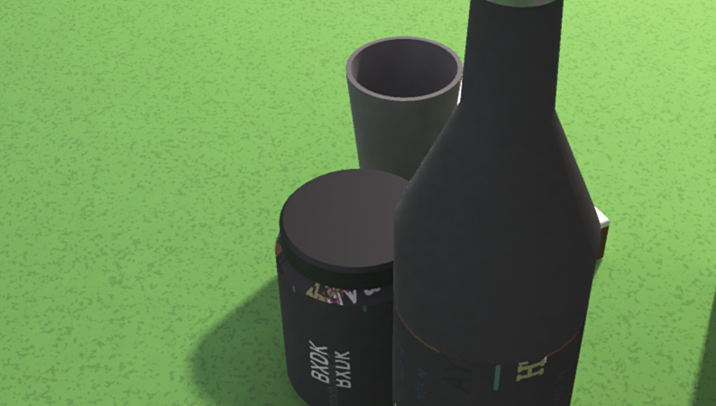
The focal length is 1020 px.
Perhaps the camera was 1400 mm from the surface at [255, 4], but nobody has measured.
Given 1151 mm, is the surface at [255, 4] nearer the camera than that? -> Yes
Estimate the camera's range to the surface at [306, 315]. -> 491 mm
